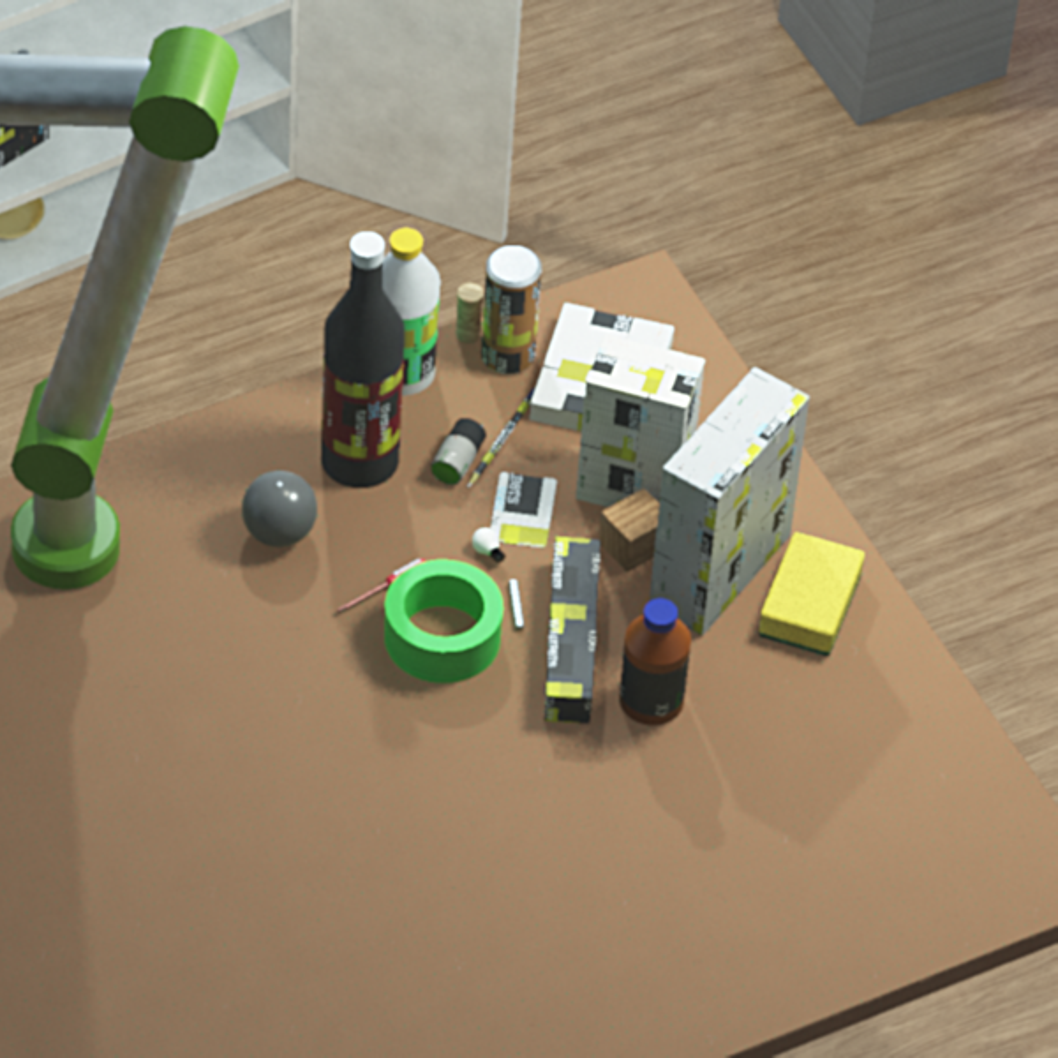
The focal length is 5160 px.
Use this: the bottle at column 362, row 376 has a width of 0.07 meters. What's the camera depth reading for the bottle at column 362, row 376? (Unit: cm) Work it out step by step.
True size = 7.0 cm (from the question)
Edges: (322, 358), (402, 362)
Size in the image = √((402 − 322)² + (362 − 358)²) = 80 px
Distance = focal length × true size ÷ size in the image = 5160 × 7.0 ÷ 80 = 451.5 cm
